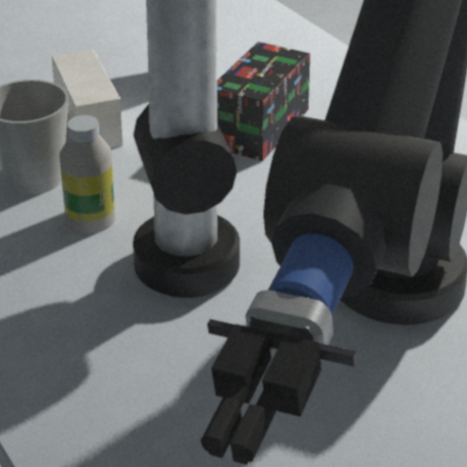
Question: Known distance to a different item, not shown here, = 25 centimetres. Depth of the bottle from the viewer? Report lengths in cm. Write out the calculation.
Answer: True size ≈ 12.2 cm
Edge pixels: (82, 115), (91, 232)
Size in pixels = √((91 - 82)² + (232 - 115)²) = 117 px
Focal length ≈ 1190 px
Depth = focal length × true size / size in pixels = 1190 × 12.2 / 117 = 124.1 cm
